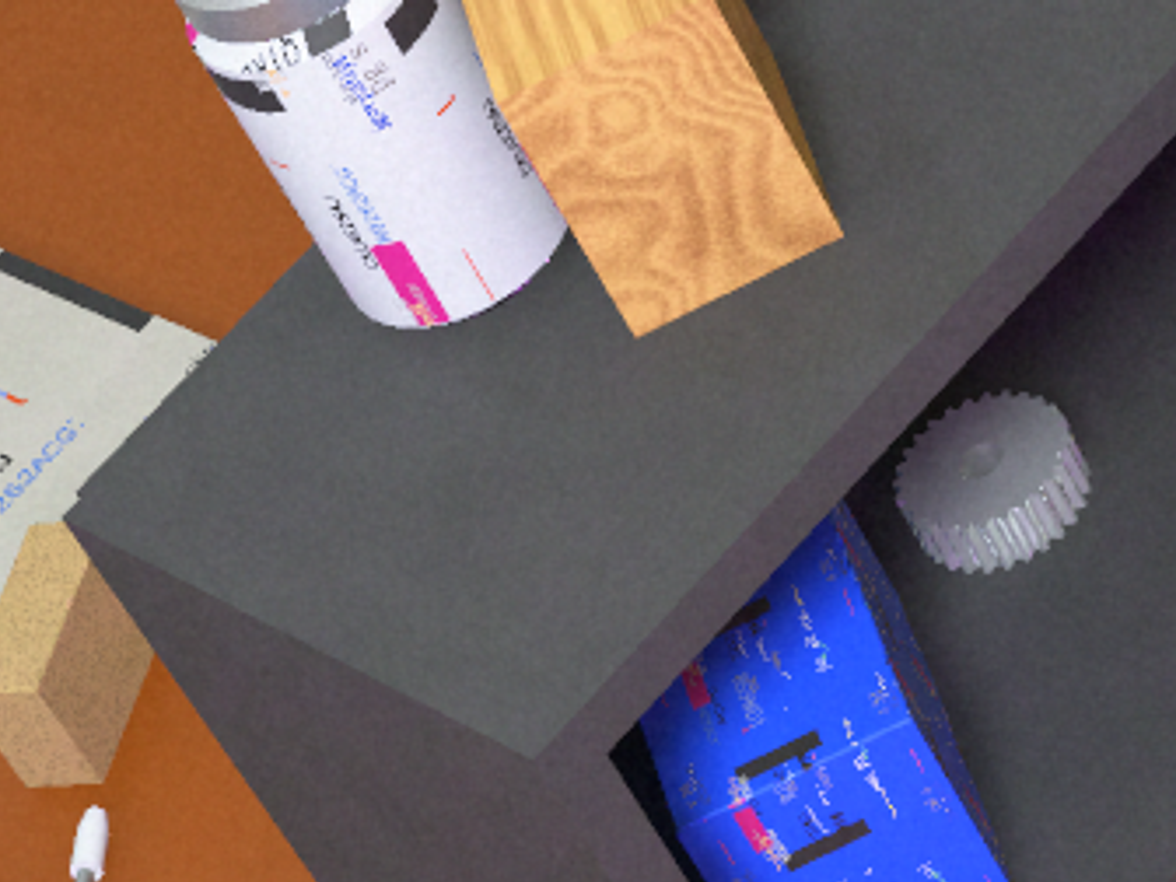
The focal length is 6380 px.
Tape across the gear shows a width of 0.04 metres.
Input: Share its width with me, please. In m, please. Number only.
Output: 0.04
